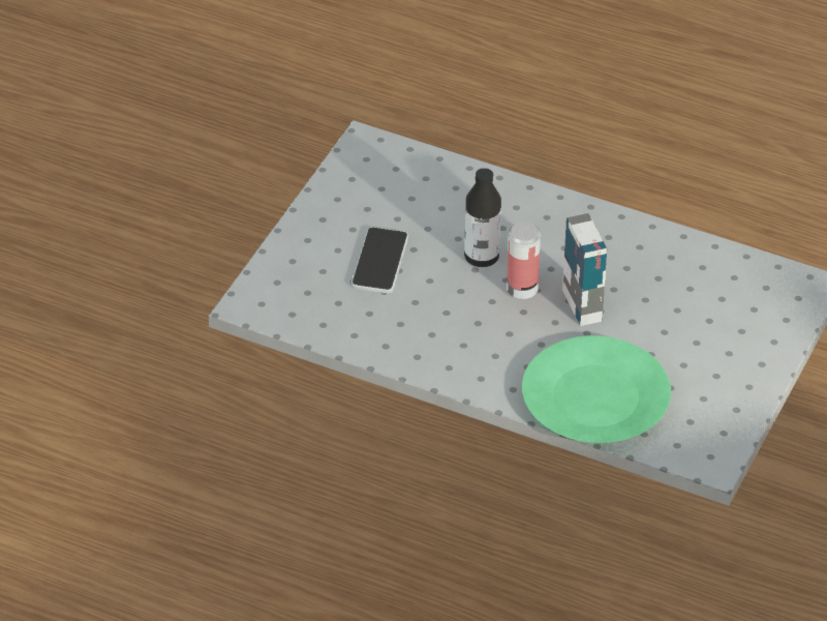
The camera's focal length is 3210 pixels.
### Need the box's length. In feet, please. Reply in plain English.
It measures roughly 0.6 ft.

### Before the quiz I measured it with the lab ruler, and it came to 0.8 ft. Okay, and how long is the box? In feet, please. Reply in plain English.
0.8 ft.

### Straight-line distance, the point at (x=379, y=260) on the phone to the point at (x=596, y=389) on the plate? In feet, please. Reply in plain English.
I get 2 ft.

